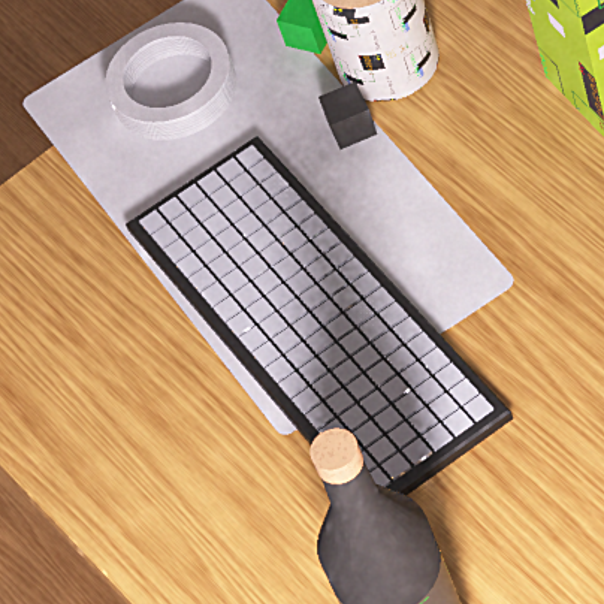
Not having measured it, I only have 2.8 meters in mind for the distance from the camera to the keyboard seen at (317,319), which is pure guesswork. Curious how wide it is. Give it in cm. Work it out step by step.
Depth ≈ 210.0 cm
Opposite edges: (256, 379), (377, 268)
Apparent span = √((377 - 256)² + (379 - 268)²) = 164 px
Focal length ≈ 2720 px
Real span = depth × apparent span / focal length = 210.0 × 164 / 2720 = 12.7 cm
